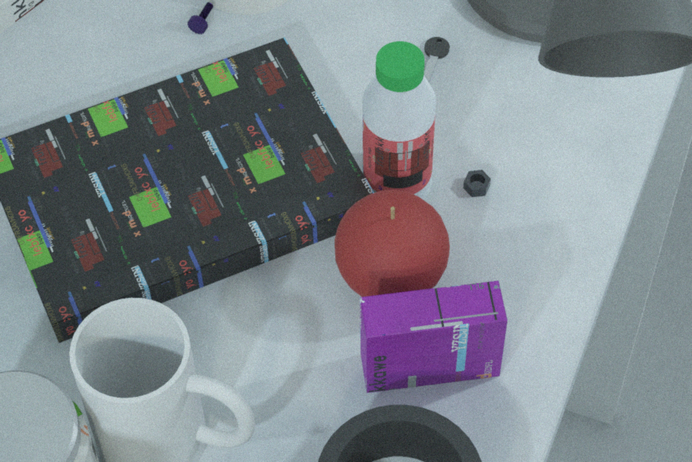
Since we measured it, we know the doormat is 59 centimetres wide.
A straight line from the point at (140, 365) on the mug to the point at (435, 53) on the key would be 33.1 centimetres long.
